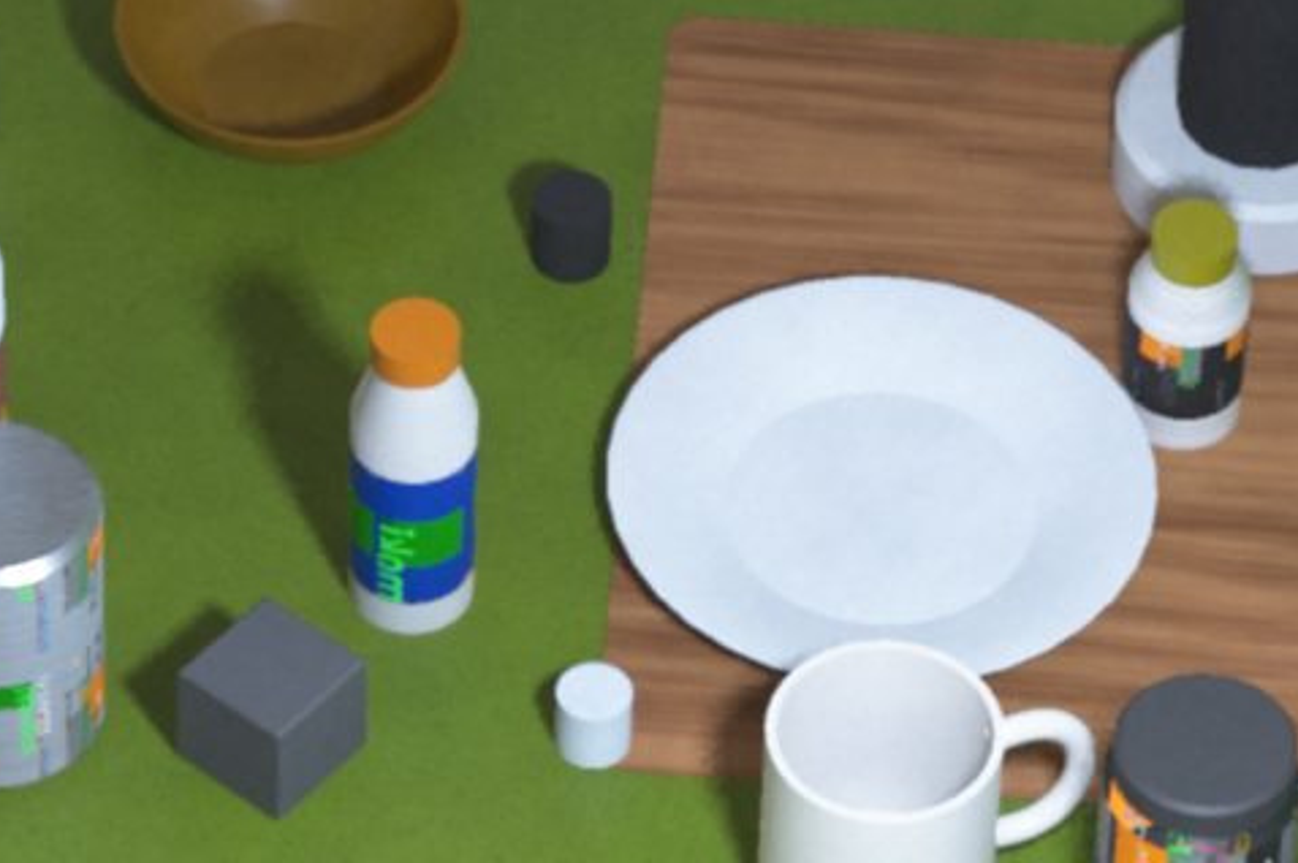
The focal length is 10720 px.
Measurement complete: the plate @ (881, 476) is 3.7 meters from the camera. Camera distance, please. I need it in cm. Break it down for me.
Depth = 370.0 cm (as stated)
No estimate is needed, so the answer is 370.0 cm.
